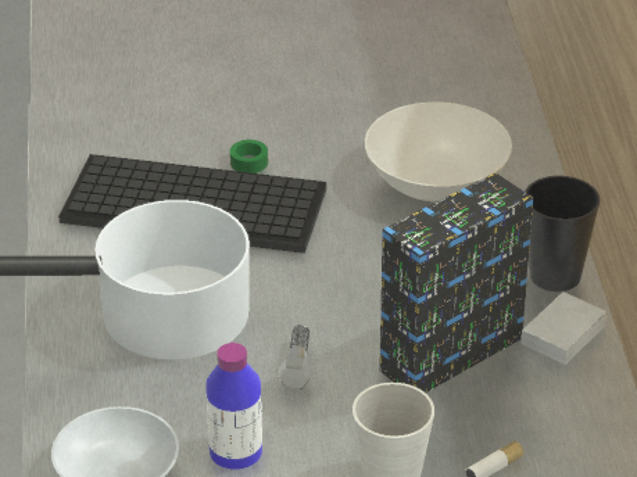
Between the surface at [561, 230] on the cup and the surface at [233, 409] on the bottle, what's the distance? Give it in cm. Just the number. 45
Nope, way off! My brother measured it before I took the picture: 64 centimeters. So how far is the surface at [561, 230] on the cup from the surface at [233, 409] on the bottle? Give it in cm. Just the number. 64
